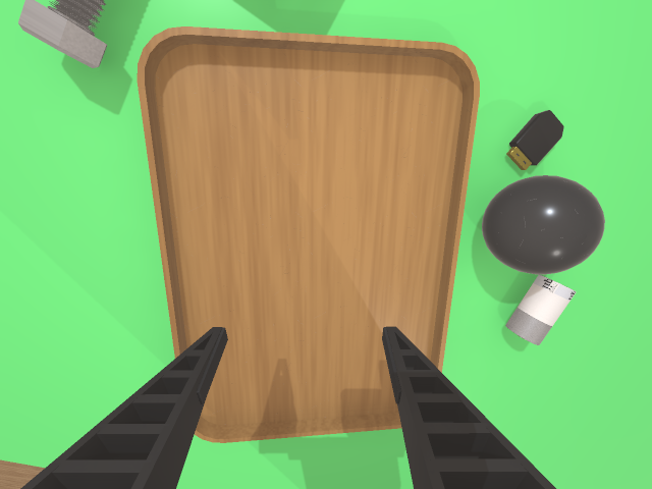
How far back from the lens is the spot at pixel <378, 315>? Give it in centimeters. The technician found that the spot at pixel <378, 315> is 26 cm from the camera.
26 cm
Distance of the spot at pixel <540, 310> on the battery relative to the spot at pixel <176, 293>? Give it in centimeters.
30.2 cm
